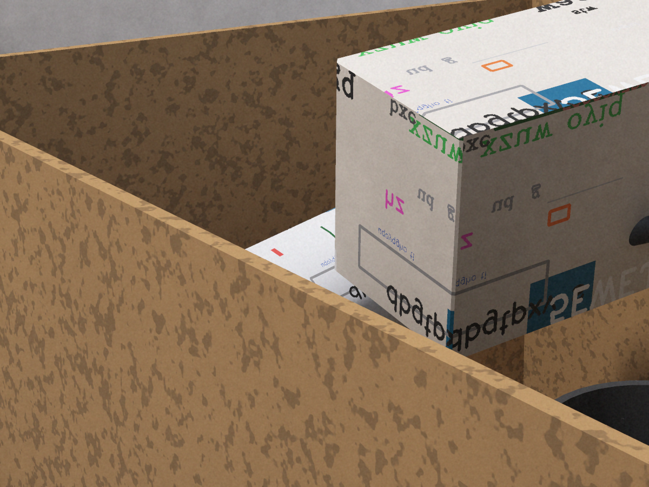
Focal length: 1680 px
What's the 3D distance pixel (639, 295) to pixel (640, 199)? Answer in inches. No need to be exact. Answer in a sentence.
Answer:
Going straight from pixel (639, 295) to pixel (640, 199) covers 7 inches.
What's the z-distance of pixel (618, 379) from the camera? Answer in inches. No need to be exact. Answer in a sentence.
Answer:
In camera coordinates, pixel (618, 379) has a depth of 29 inches.
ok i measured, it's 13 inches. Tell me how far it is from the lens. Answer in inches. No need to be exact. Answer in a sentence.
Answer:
Pixel (618, 379) sits 13 inches from the camera.
